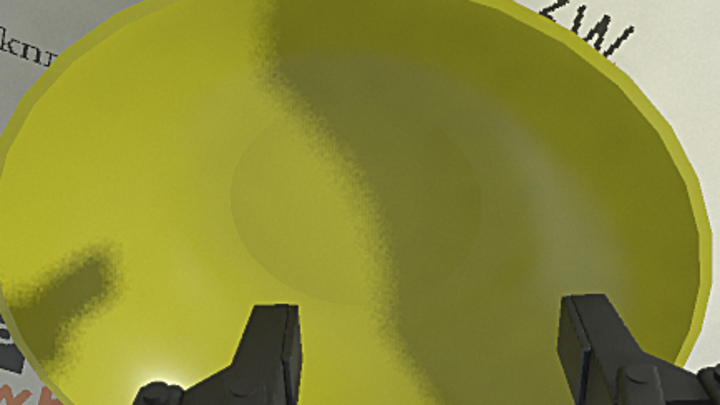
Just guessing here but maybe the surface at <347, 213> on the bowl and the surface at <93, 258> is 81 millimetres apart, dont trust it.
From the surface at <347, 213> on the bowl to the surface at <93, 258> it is 77 millimetres.
